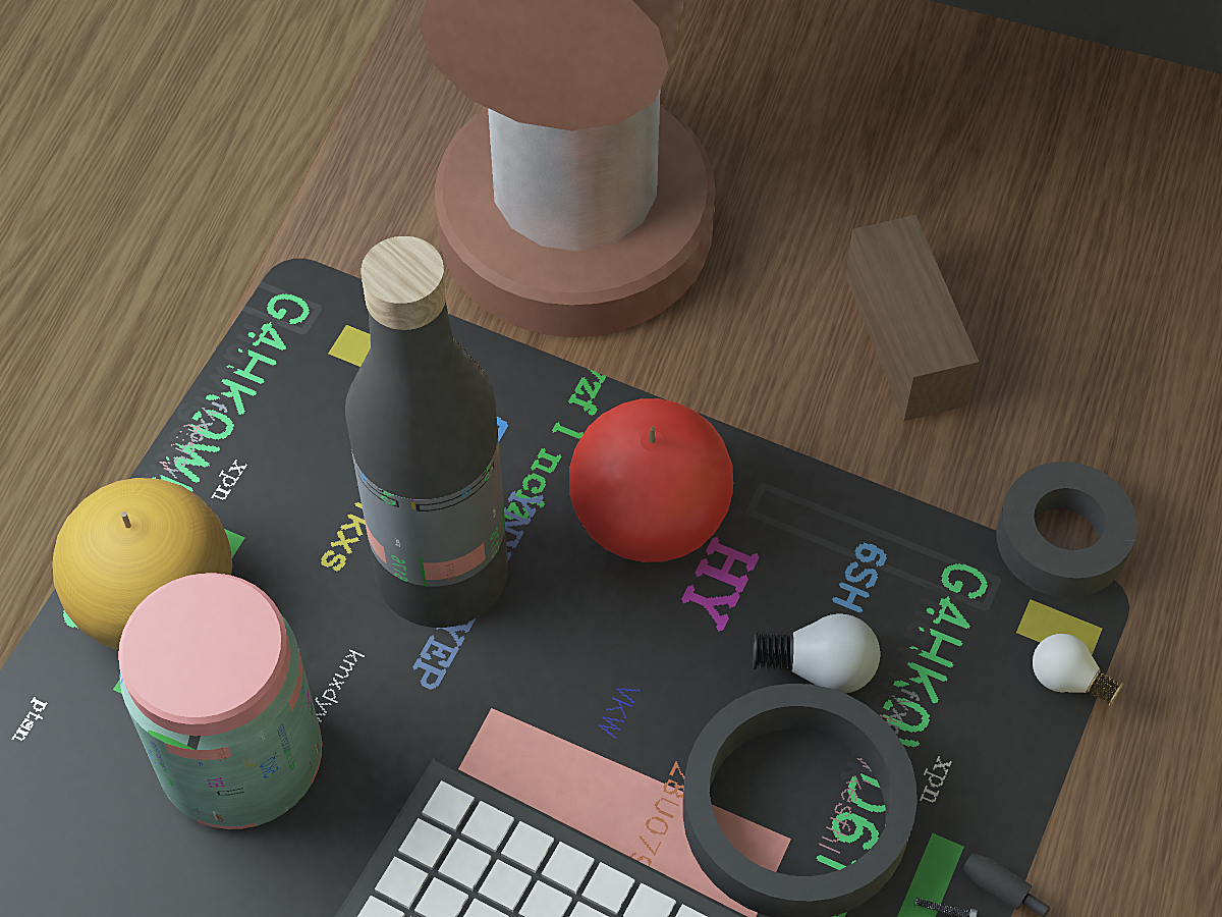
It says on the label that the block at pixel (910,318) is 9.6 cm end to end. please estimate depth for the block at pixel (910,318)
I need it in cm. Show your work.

True size ≈ 9.6 cm (as stated)
Edges: (873, 224), (949, 410)
Size in the image = √((949 − 873)² + (410 − 224)²) = 201 px
Focal length ≈ 2240 px
Distance = focal length × true size ÷ size in the image = 2240 × 9.6 ÷ 201 = 107.0 cm
